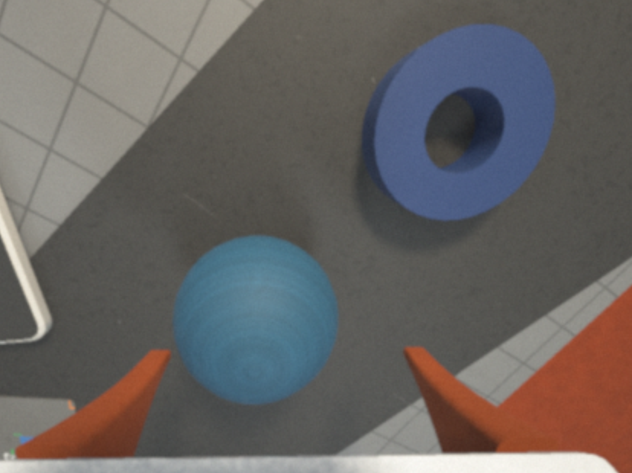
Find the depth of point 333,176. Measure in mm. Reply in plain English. The camera is separated from point 333,176 by 148 mm.
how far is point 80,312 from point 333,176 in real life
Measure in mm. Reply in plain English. Measured point to point, point 333,176 and point 80,312 are 146 mm apart.
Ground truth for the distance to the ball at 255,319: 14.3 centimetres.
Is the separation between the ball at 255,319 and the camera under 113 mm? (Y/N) N
